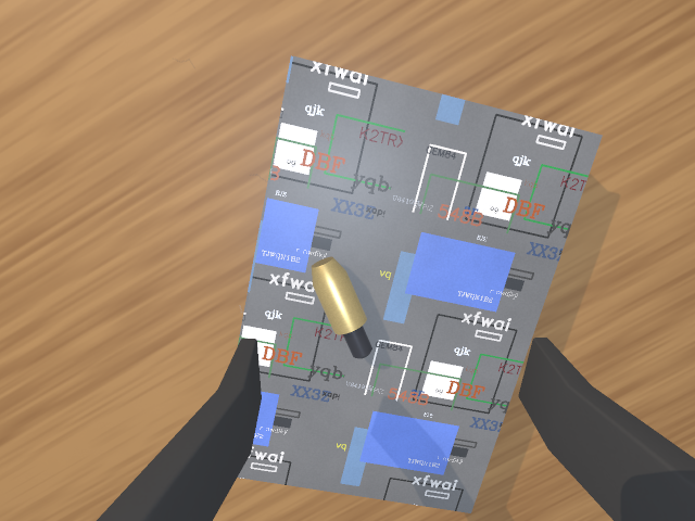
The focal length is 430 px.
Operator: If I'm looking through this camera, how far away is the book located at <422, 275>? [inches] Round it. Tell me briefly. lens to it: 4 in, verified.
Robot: The range from the camera to the book located at <422, 275> is 4 in.
